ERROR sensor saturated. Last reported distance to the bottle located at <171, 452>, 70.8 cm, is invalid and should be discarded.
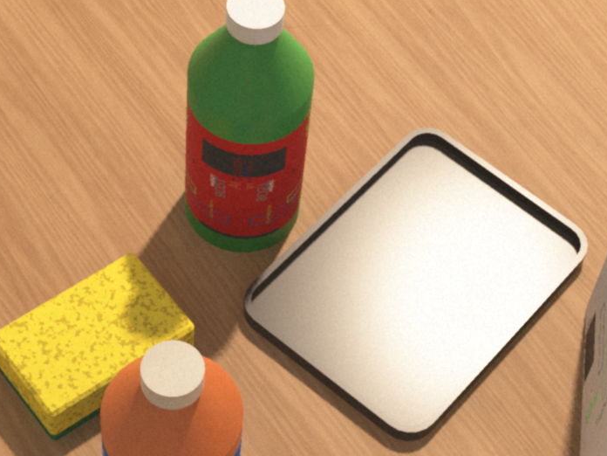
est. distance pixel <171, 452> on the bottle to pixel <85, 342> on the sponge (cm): 14.1
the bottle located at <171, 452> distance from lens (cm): 82.1
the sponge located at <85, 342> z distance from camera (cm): 94.3
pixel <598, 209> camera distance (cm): 105.4
